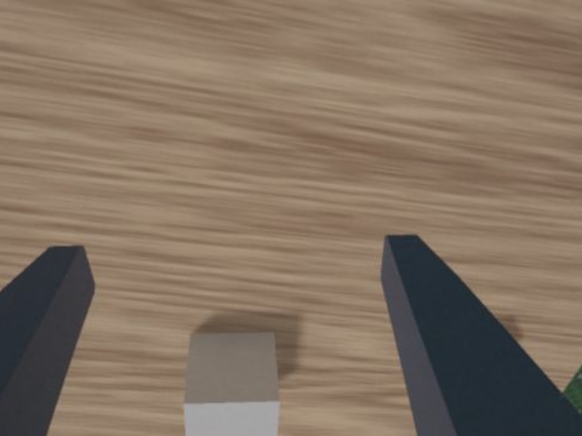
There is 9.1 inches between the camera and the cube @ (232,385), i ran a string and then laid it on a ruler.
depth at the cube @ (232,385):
9.1 inches
